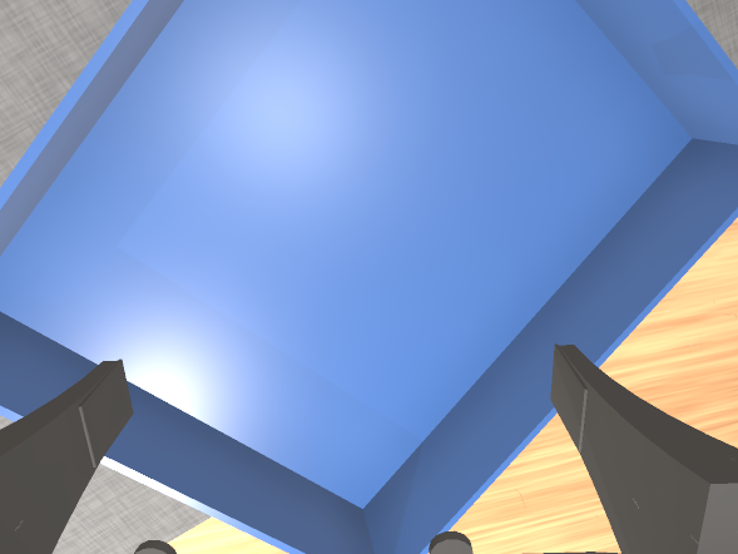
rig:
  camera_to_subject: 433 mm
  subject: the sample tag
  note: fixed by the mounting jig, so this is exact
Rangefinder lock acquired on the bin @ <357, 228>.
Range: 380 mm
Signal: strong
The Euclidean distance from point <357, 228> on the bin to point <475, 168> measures 90 mm.
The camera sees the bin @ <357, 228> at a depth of 380 mm.
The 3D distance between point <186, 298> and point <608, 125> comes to 312 mm.
